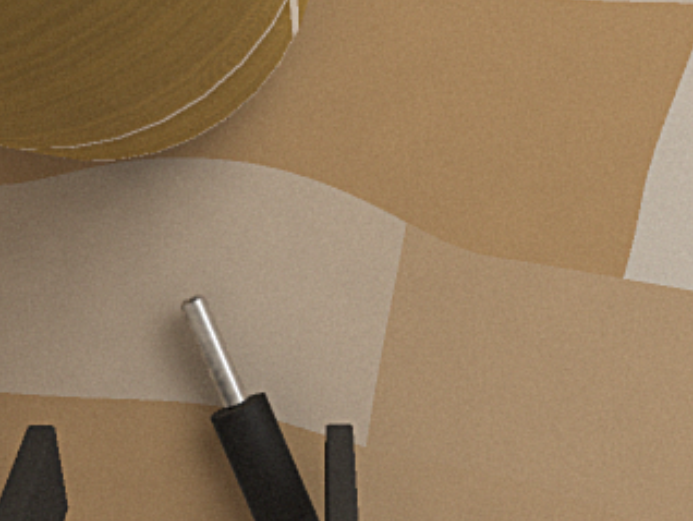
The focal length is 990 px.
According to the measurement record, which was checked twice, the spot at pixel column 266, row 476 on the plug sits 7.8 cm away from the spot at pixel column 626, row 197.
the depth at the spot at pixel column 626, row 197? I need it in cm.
17.3
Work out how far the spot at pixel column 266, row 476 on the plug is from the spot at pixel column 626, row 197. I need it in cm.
7.8
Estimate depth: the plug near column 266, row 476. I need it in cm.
16.3
